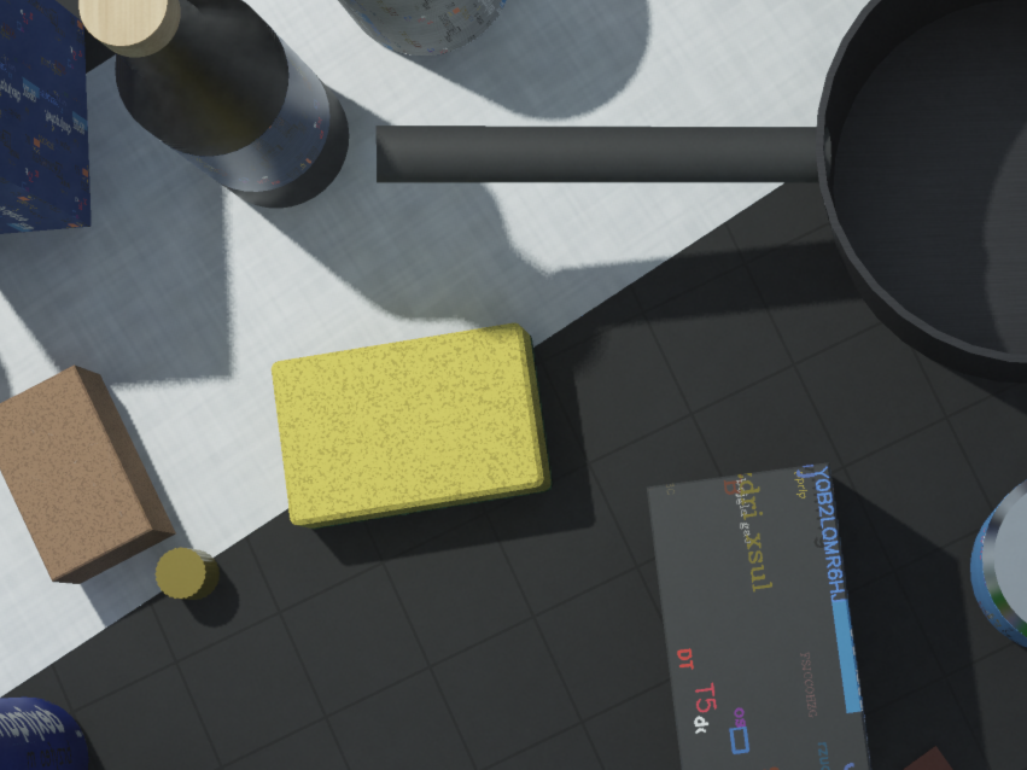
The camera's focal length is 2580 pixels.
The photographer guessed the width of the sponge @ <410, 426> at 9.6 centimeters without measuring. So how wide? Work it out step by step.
Depth: about 103.7 cm
Edges: (397, 342), (424, 510)
Size in pixels = sqrt((424 - 397)^2 + (510 - 342)^2) = 170 px
Actual size = depth * size in pixels / focal length = 103.7 * 170 / 2580 = 6.8 cm
